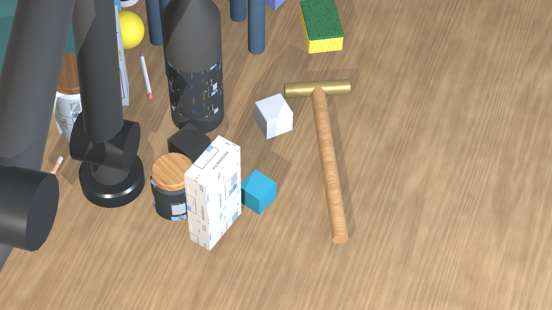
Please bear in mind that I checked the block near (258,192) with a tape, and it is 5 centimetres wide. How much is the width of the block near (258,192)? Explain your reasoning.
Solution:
Actual size = 5.0 cm (from the question)
Answer: 5.0 cm
